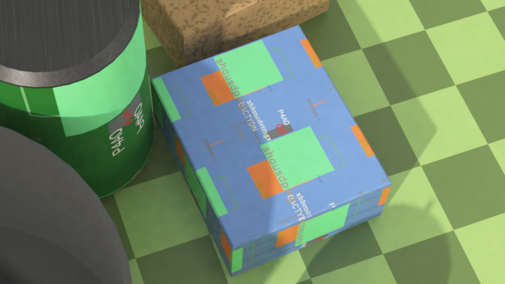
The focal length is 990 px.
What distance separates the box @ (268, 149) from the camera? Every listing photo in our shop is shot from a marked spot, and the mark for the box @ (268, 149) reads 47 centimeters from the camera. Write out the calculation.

Depth = 47.0 cm (as stated)
There's nothing to calculate: the depth is 47.0 cm.
